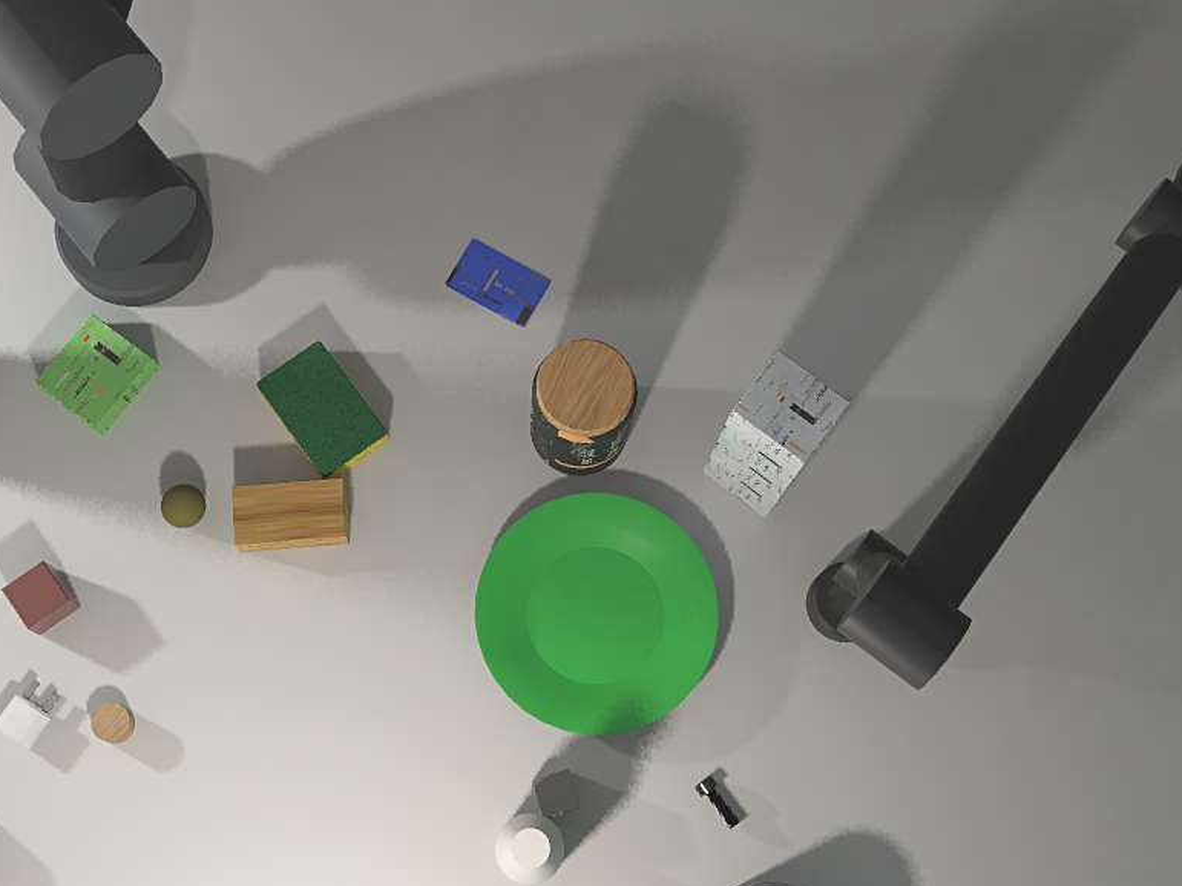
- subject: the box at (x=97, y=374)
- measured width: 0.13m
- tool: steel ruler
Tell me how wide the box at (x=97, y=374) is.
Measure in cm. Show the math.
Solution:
True span ≈ 13.0 cm (given)
No estimate is needed, so the answer is 13.0 cm.
